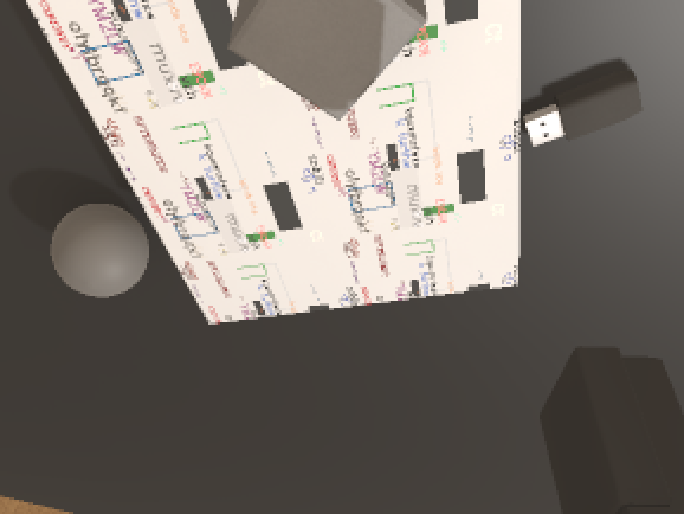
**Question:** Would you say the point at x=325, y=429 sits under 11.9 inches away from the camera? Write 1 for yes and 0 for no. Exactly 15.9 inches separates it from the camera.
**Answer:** 0

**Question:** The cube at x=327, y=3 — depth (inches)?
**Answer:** approximately 5 inches

